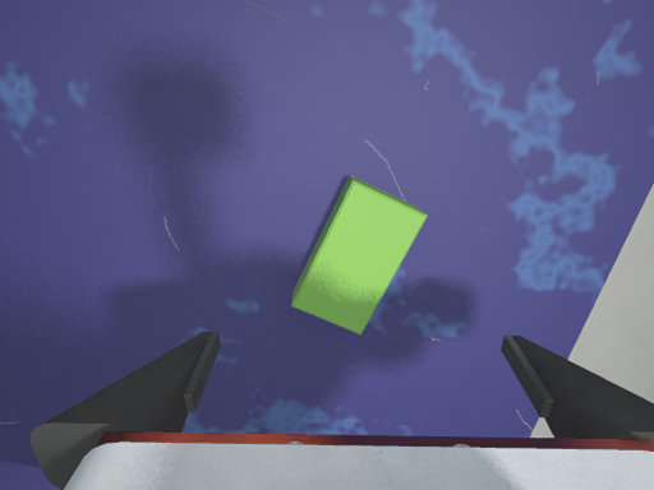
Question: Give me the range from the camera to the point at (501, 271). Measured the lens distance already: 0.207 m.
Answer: 0.207 m.

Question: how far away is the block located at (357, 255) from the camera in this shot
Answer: Approximately 0.182 m.

